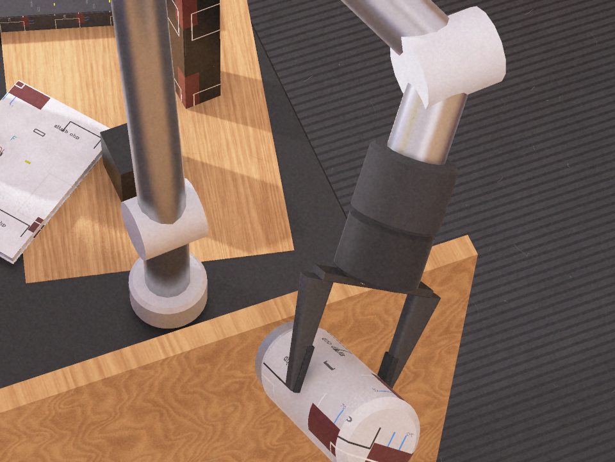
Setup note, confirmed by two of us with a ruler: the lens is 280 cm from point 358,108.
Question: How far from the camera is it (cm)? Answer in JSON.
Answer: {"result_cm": 280}

